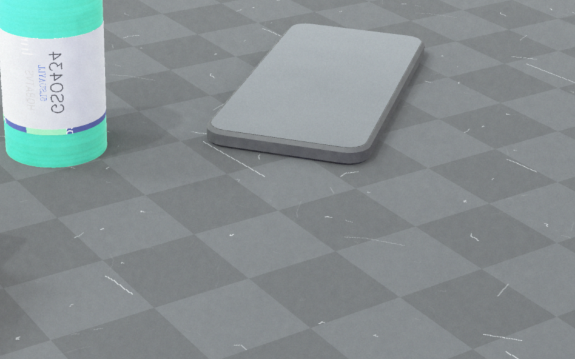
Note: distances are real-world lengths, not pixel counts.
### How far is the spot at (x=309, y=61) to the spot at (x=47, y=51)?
16.4cm

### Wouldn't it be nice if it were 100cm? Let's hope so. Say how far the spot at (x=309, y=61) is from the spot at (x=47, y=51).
16.4cm

